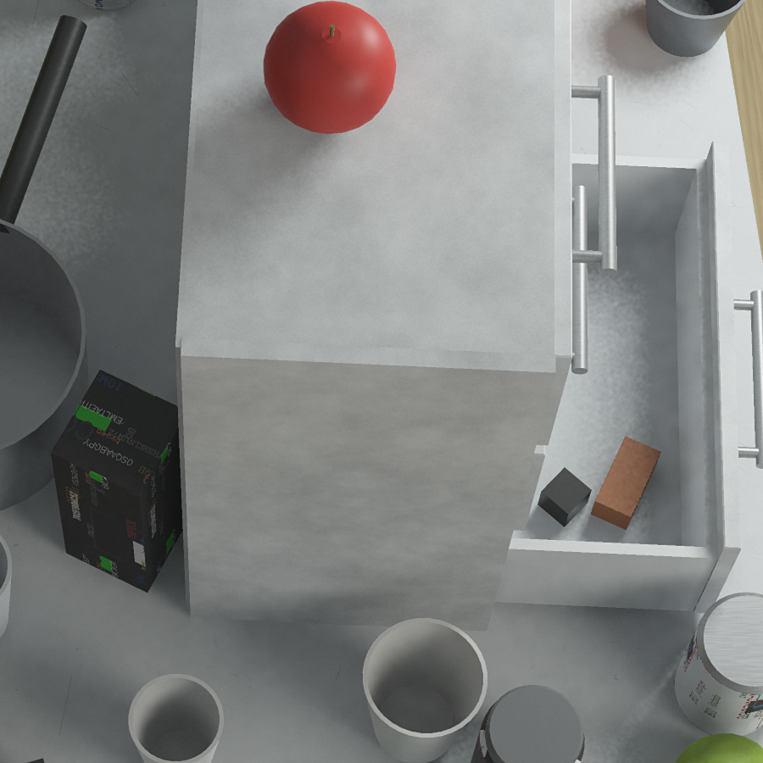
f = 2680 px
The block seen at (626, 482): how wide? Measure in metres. It measures about 0.03 metres.
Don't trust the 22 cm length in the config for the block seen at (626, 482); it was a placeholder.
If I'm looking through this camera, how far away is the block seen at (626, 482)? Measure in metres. 1.97 metres.
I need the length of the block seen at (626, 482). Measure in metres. My estimate is 0.06 metres.
